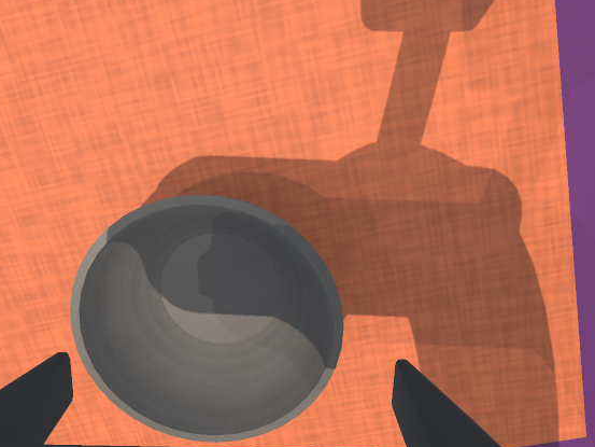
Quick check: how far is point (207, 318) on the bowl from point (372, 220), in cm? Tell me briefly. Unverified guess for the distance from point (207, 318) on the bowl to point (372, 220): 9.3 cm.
It comes to 7.6 cm.

